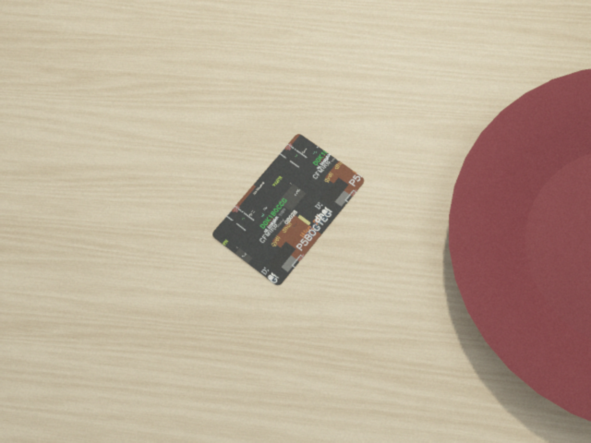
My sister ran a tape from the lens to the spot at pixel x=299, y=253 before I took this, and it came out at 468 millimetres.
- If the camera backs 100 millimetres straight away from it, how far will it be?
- 568 millimetres
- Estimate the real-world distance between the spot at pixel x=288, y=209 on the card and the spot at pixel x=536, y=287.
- 147 millimetres
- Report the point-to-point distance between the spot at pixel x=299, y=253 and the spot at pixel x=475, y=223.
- 100 millimetres
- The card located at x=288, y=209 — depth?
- 477 millimetres
